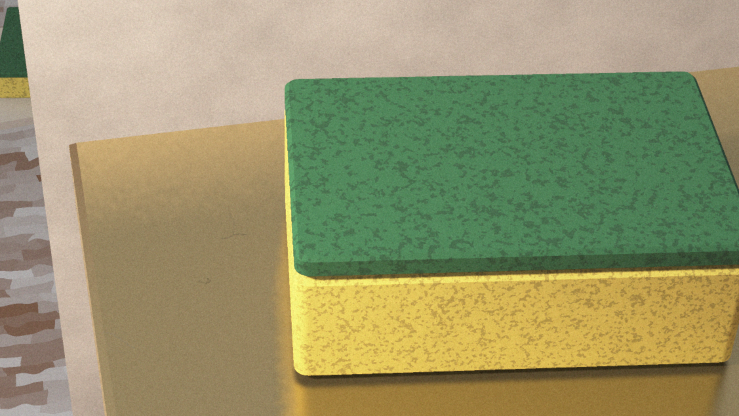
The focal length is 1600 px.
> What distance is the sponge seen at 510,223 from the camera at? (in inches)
About 13.8 inches from the camera.
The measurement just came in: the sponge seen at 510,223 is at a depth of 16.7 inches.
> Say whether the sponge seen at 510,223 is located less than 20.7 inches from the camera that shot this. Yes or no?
Yes.
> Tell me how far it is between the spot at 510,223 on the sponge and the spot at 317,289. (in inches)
2.1 inches
